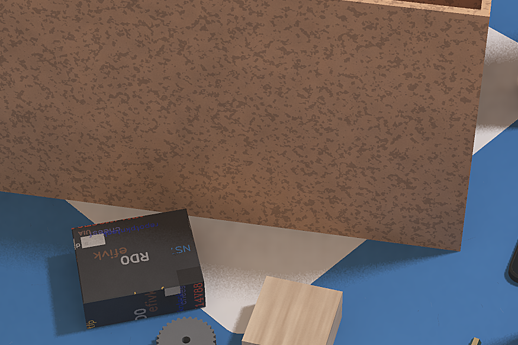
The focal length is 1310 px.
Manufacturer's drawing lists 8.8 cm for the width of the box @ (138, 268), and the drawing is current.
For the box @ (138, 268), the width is 8.8 cm.
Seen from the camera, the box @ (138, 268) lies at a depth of 97.5 cm.
